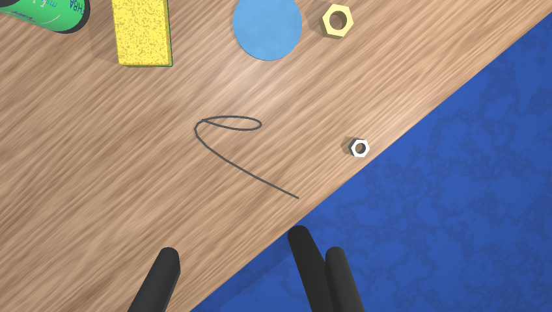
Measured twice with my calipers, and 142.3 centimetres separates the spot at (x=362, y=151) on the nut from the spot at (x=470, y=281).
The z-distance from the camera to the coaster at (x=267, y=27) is 46 centimetres.
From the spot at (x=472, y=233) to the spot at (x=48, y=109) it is 168.4 centimetres.
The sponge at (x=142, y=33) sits 41.5 centimetres from the camera.
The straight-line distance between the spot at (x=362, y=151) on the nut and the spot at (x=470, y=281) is 142.3 centimetres.
